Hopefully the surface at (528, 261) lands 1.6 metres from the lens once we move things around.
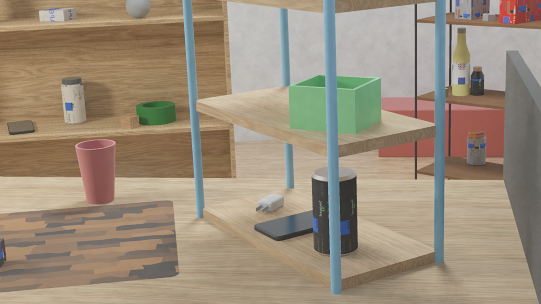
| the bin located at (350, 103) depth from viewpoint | 1.24 metres |
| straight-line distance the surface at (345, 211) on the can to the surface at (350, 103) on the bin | 0.17 metres |
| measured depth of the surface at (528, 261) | 1.3 metres |
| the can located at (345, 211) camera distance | 1.3 metres |
